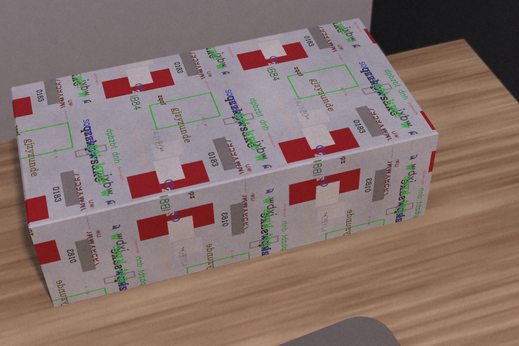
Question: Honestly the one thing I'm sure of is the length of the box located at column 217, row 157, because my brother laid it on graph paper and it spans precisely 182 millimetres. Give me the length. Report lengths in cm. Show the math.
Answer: Physical span = 18.2 cm (your figure)
Answer: 18.2 cm
